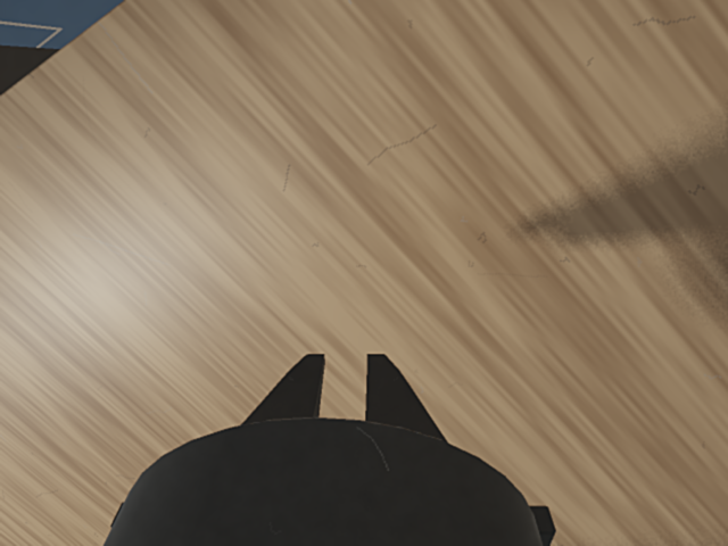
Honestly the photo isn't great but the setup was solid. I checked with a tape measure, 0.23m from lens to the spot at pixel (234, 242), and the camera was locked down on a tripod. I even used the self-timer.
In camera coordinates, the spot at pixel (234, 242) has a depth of 0.23m.
